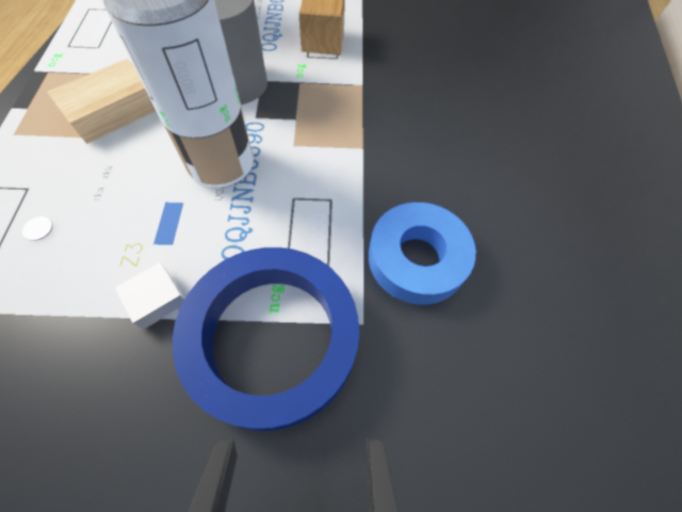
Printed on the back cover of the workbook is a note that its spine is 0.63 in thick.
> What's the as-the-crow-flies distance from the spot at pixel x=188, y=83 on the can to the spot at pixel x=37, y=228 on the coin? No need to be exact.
about 7 in
